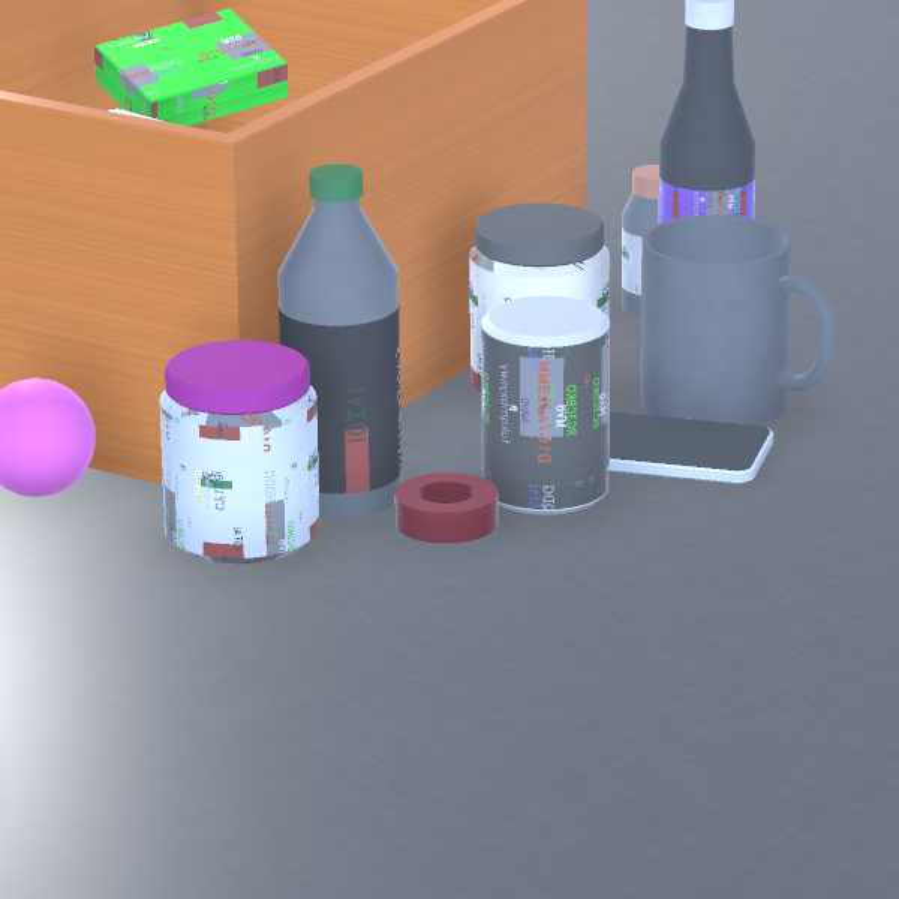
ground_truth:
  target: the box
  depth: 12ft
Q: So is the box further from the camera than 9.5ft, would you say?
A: Yes
